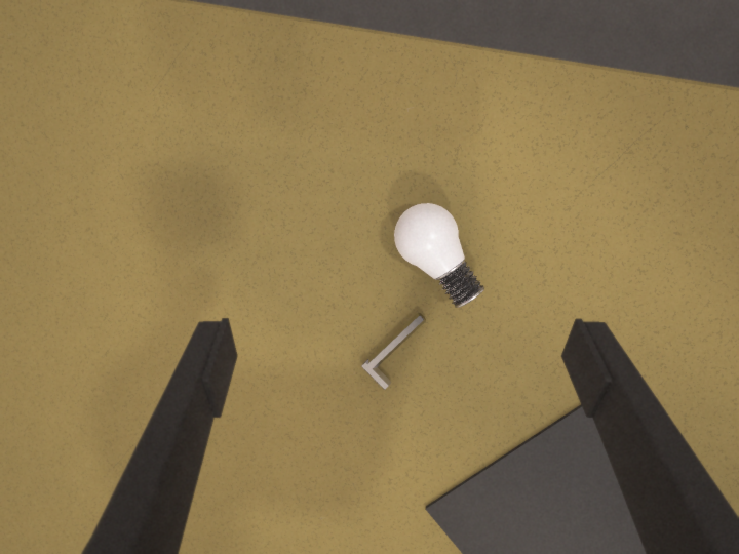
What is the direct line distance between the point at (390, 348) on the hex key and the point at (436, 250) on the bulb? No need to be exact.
Somewhere around 6 cm.
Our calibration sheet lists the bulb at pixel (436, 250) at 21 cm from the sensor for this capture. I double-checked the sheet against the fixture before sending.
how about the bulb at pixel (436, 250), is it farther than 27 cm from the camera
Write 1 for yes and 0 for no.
0
